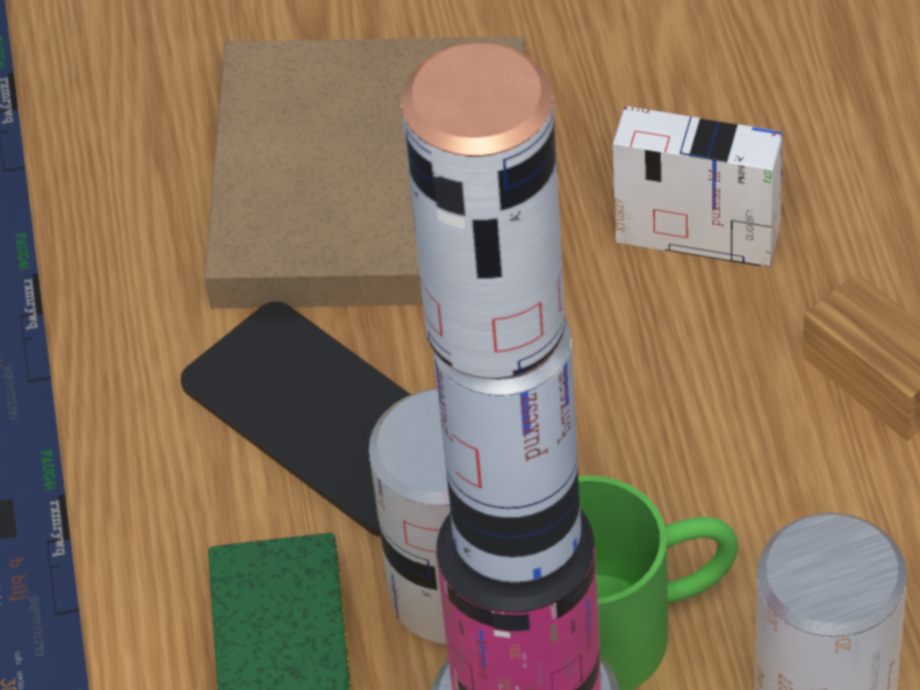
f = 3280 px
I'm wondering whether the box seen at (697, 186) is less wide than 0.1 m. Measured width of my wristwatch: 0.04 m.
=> Yes
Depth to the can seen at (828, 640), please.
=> Approx. 1.43 m
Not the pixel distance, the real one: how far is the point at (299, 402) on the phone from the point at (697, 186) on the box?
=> Approx. 0.23 m
